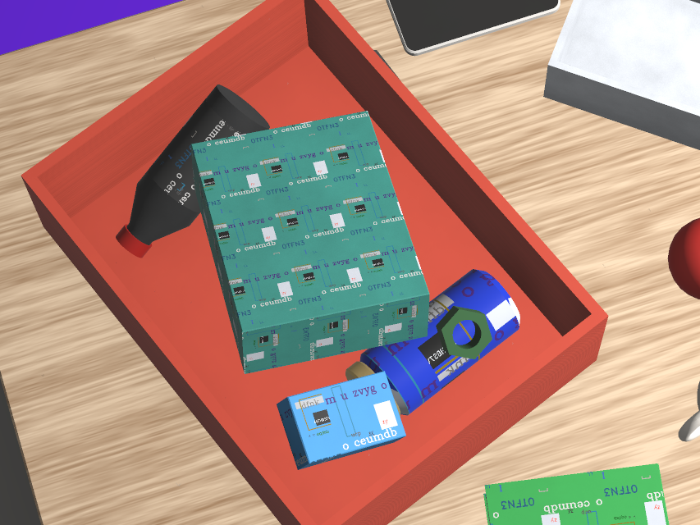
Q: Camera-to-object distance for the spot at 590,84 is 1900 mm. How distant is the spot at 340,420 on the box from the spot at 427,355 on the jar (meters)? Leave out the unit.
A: 0.1
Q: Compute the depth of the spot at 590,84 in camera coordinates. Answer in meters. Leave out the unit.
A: 1.9
